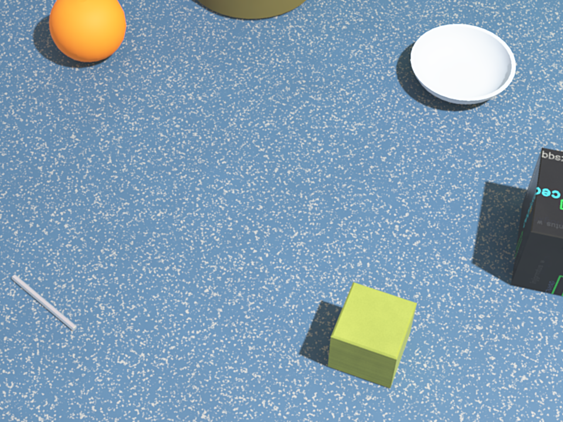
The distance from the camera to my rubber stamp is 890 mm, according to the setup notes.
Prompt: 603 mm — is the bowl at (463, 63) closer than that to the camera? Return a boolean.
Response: False

